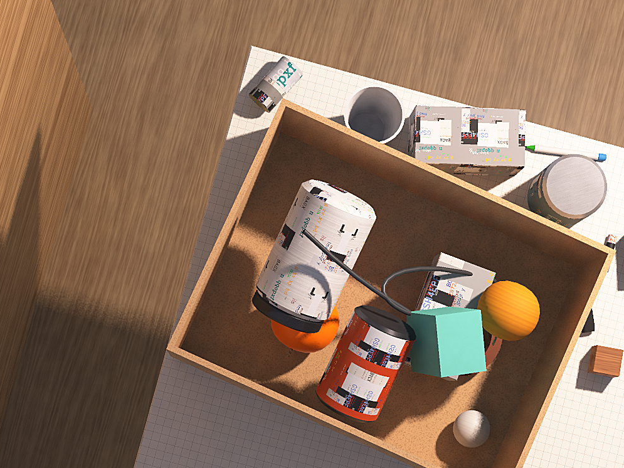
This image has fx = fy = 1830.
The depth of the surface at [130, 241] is 9.8ft.
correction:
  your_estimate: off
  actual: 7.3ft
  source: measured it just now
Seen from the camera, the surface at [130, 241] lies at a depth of 7.3ft.
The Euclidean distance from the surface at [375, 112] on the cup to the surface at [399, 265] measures 0.4ft.
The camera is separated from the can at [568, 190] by 5ft.
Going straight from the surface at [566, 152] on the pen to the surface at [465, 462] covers 0.9ft.
